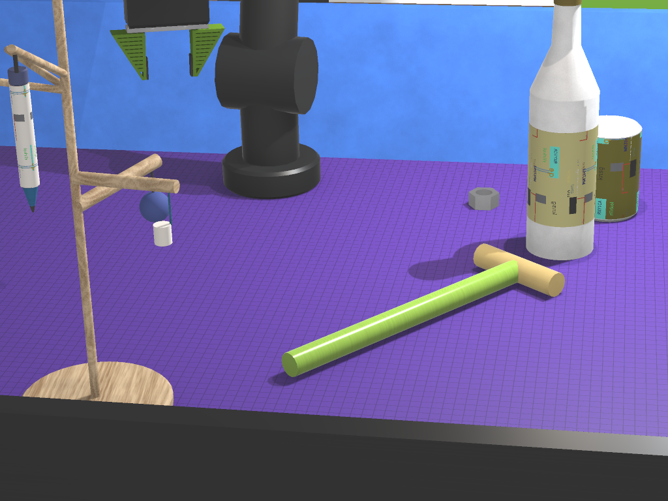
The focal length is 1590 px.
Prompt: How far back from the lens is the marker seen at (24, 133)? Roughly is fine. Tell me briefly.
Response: 123 centimeters from the camera.

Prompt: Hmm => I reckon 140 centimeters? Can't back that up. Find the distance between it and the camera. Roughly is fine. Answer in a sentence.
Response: The camera is 123 centimeters from the marker seen at (24, 133).

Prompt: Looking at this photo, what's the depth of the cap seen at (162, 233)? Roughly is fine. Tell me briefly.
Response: Approximately 138 centimeters.

